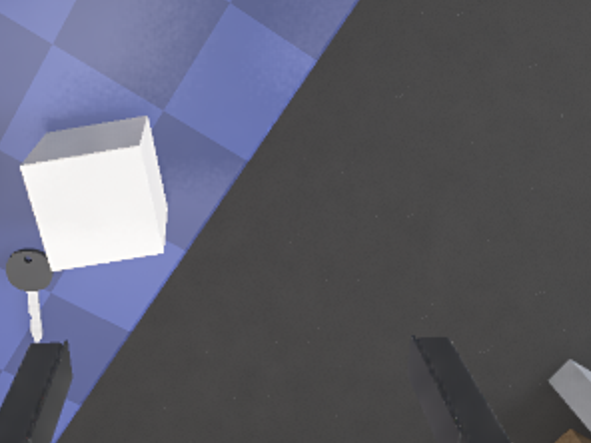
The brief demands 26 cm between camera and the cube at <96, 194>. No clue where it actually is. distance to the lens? 23.9 cm
